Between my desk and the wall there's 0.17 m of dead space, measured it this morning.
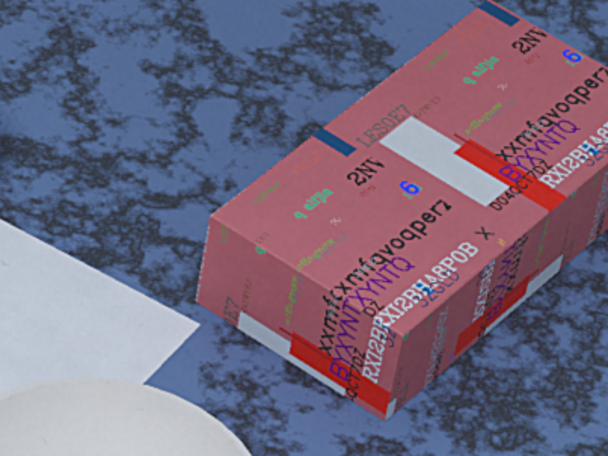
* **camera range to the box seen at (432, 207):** 1.97 m
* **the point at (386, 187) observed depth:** 1.98 m
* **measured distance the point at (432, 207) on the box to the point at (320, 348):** 0.09 m
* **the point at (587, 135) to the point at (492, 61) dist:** 0.06 m
